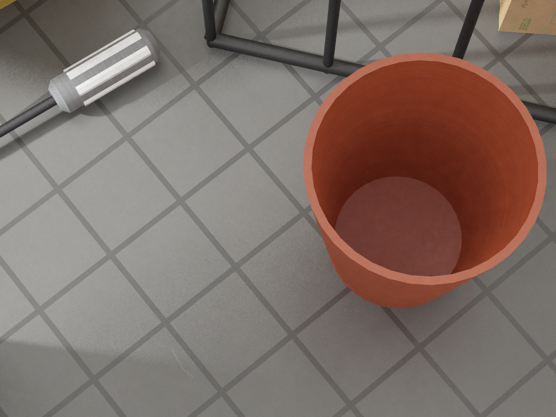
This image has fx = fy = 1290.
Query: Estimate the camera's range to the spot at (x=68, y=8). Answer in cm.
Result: 58.7
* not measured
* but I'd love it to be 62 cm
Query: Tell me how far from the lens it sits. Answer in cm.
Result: 58.7
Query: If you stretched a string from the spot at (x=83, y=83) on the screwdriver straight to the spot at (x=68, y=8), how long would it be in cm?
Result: 4.7
